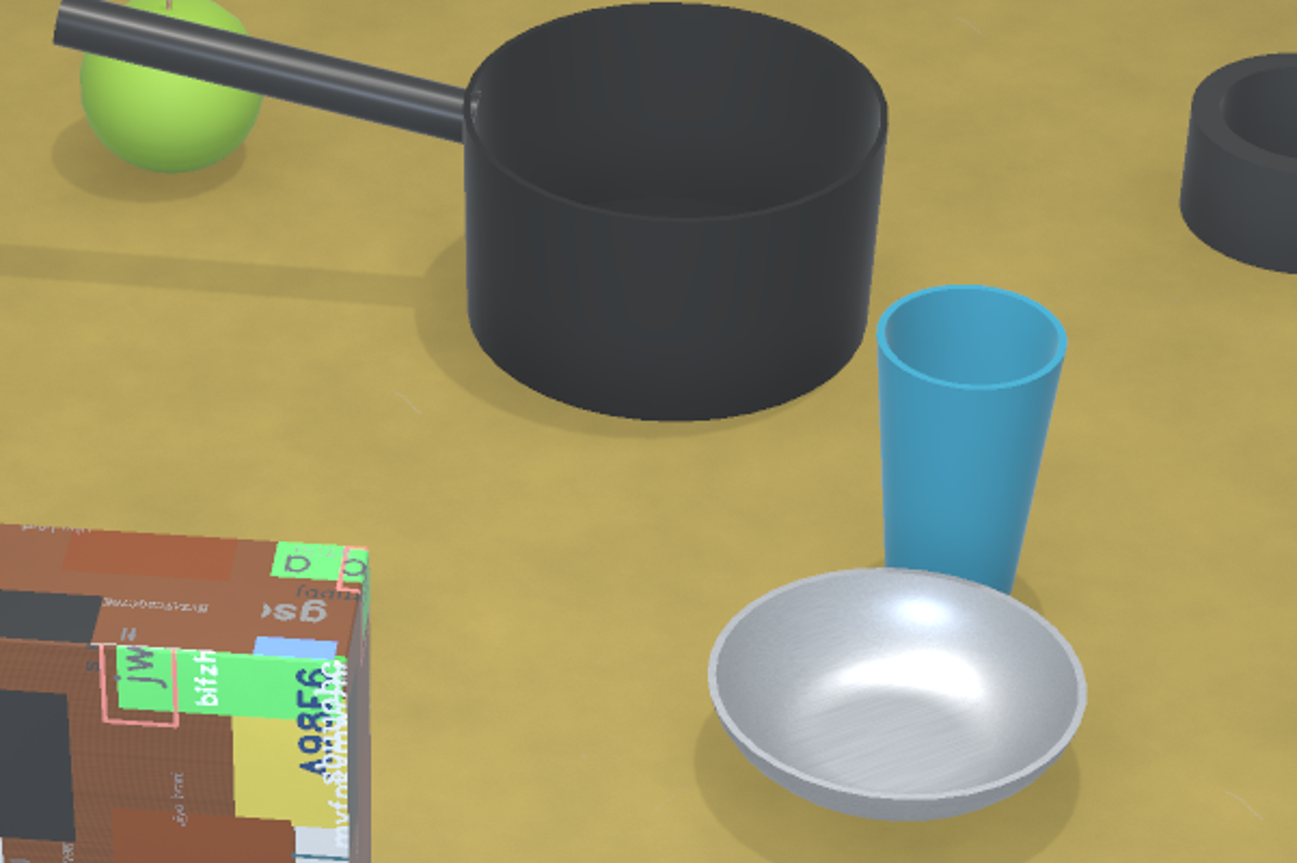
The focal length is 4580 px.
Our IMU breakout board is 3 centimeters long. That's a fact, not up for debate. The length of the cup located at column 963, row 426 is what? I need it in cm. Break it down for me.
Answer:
Distance from the camera ~ 170.6 cm
Edge pixels: (919, 568), (983, 286)
Size in pixels = sqrt((983 - 919)**2 + (568 - 286)**2) = 289 px
Actual size = distance from the camera * size in pixels / focal length = 170.6 * 289 / 4580 = 10.8 cm
